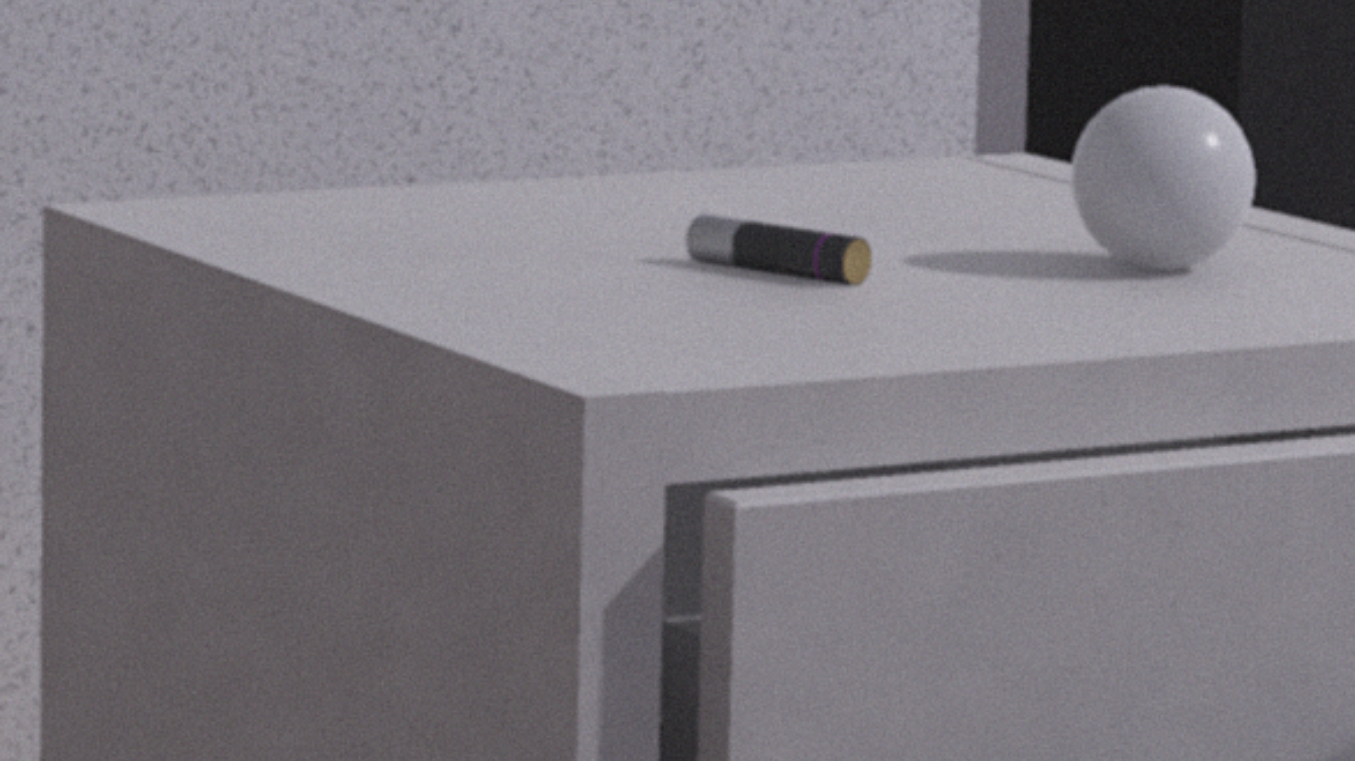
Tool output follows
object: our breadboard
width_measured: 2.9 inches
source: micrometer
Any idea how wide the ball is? Around 1.5 inches.
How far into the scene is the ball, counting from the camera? Around 44.3 inches.
